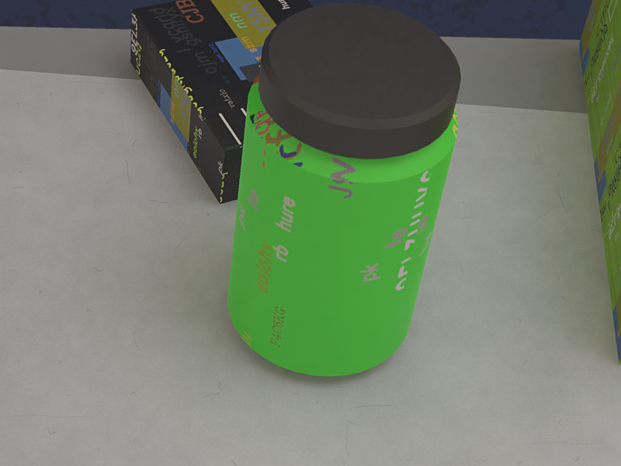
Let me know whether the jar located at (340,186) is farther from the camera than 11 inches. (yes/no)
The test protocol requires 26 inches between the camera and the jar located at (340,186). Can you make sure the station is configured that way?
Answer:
yes
